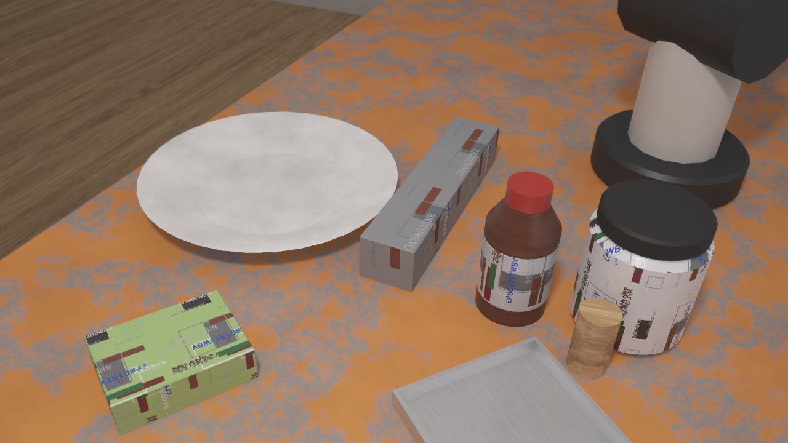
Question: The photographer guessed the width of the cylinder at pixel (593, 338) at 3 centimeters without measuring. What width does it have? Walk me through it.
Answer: Distance from the camera ≈ 44.8 cm
Edges: (573, 333), (613, 343)
Span in the image = √((613 - 573)² + (343 - 333)²) = 41 px
Focal length ≈ 710 px
True span = distance from the camera · span in the image / focal length = 44.8 · 41 / 710 = 2.6 cm
